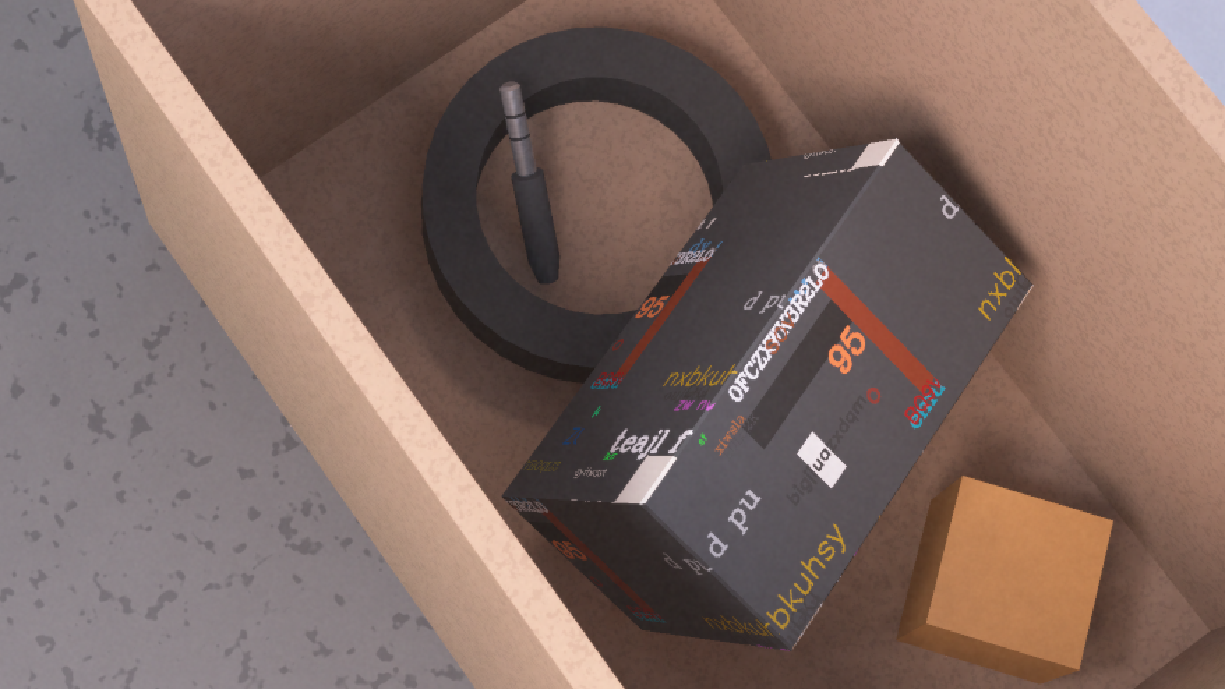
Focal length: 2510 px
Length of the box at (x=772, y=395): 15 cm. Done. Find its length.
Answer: 15 cm.
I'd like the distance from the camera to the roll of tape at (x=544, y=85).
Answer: The camera is 79.9 cm from the roll of tape at (x=544, y=85).
